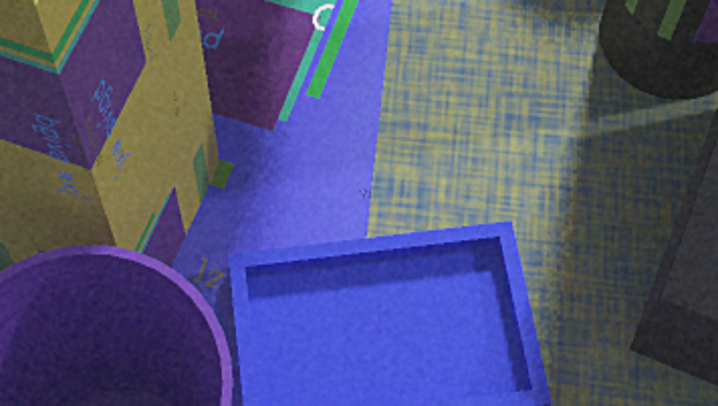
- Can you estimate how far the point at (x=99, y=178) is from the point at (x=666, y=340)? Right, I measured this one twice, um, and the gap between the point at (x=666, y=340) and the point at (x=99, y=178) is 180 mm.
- 180 mm
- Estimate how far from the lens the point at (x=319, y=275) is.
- About 433 mm
